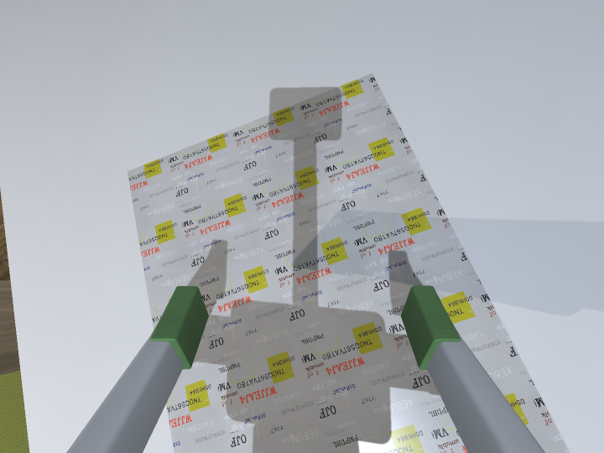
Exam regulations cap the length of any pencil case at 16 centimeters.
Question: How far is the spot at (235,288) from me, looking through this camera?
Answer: 17.6 centimeters.

